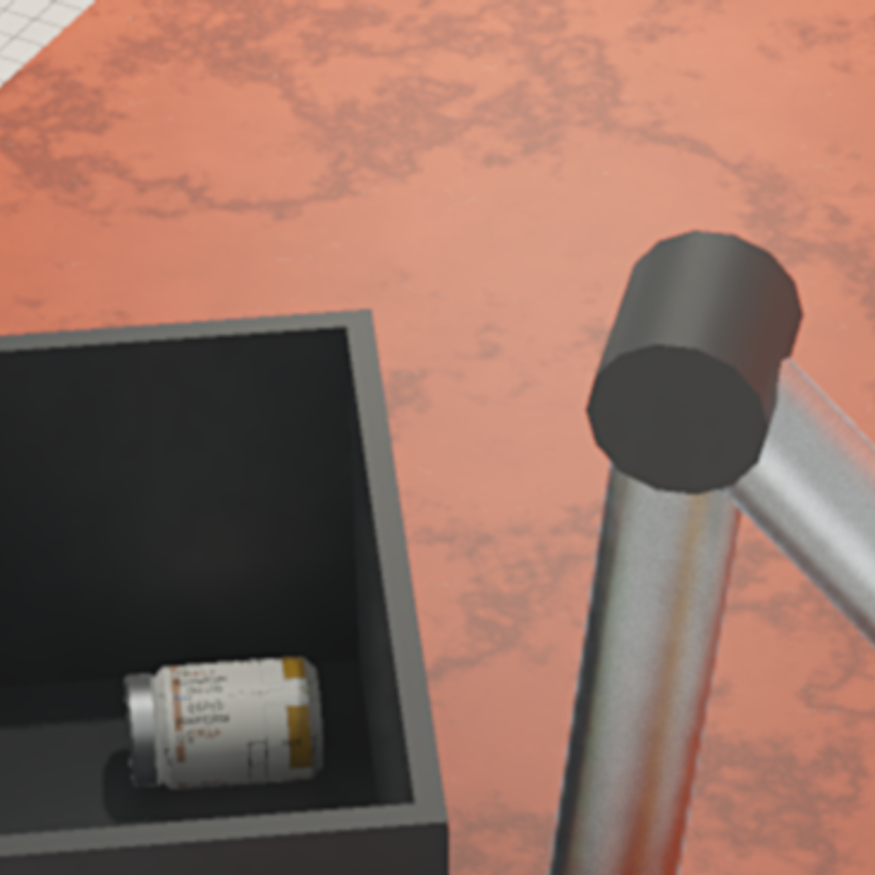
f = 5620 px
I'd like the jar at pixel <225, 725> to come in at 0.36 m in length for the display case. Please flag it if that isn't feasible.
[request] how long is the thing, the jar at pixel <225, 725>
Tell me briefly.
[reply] The span of the jar at pixel <225, 725> along its longest direction is 0.1 m.
